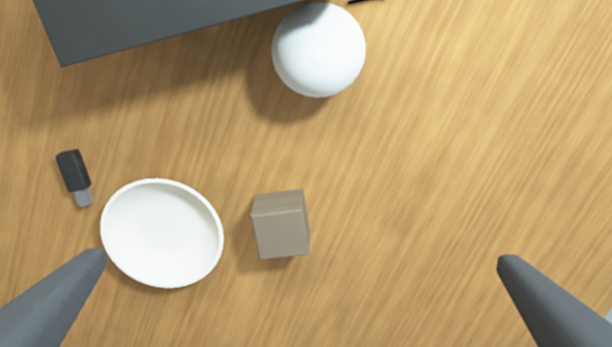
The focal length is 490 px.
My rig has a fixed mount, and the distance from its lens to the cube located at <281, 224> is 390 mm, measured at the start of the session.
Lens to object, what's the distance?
390 mm
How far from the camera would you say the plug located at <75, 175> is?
407 mm
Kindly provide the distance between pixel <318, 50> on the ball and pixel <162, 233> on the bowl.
228 mm
